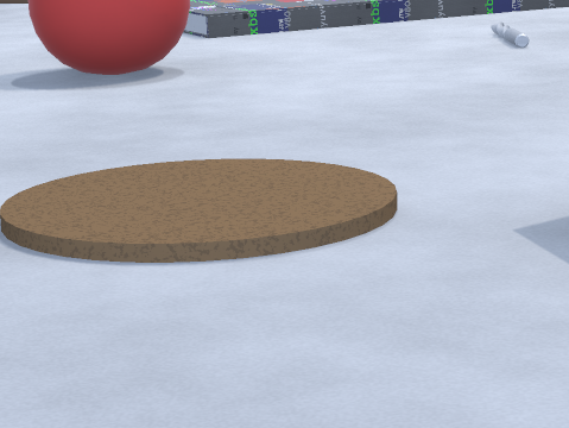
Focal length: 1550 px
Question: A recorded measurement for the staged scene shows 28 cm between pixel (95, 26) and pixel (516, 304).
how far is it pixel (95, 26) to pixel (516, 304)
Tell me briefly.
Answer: Straight-line distance, pixel (95, 26) to pixel (516, 304): 28 cm.

